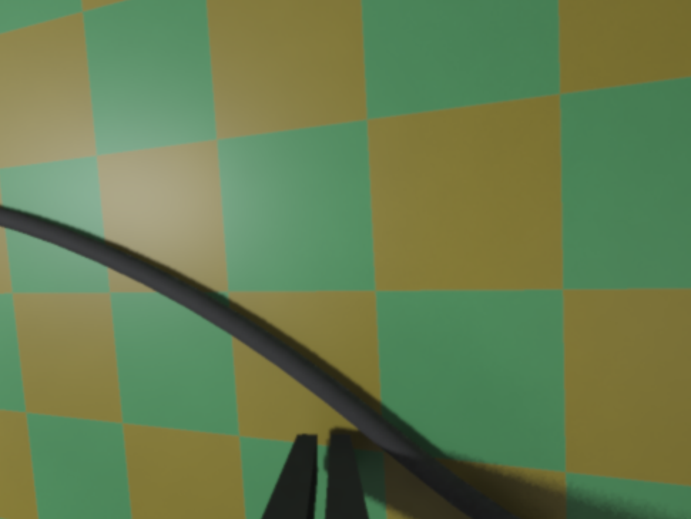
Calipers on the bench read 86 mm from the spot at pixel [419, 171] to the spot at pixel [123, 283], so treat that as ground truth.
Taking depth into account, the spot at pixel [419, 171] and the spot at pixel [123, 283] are 86 mm apart.
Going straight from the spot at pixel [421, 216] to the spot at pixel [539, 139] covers 27 mm.
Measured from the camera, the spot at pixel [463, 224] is 85 mm away.
